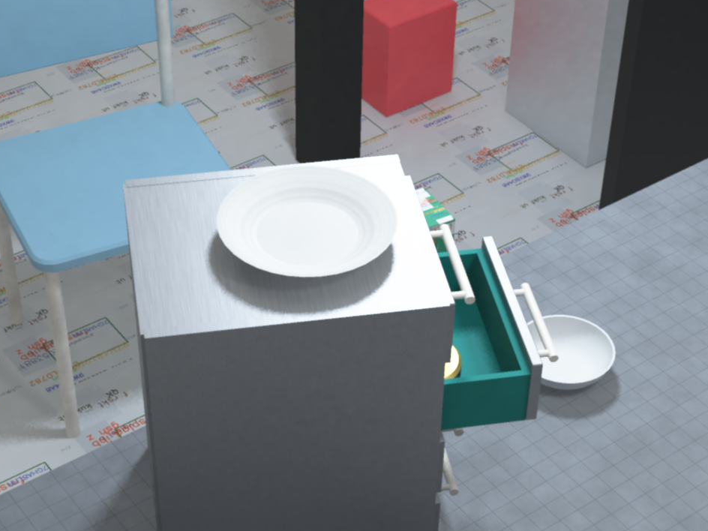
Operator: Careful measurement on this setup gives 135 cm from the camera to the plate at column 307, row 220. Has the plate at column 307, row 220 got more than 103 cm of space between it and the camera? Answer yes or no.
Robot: yes
